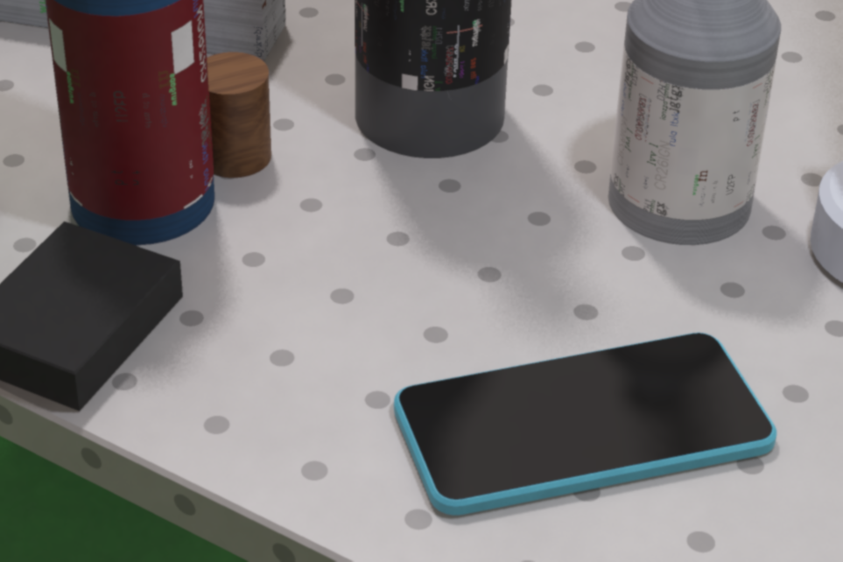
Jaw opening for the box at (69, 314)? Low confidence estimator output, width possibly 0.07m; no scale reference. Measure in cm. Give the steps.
Distance from the camera ~ 79.1 cm
Opposite edges: (5, 382), (130, 244)
Span in the image = sqrt((130 - 5)**2 + (382 - 244)**2) = 186 px
Focal length ~ 1820 px
True span = distance from the camera * span in the image / focal length = 79.1 * 186 / 1820 = 8.1 cm
